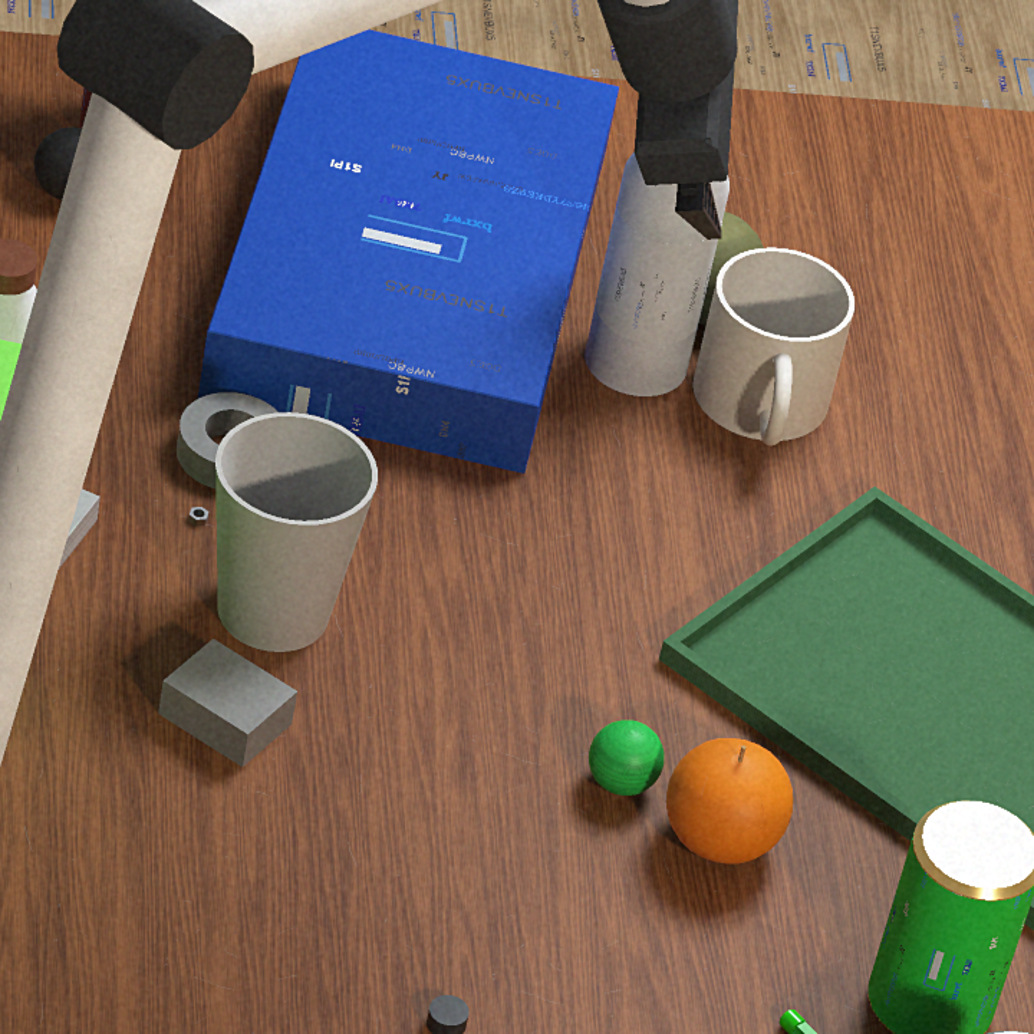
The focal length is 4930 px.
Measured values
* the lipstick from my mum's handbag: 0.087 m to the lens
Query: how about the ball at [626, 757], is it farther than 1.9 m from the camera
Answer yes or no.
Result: Yes.
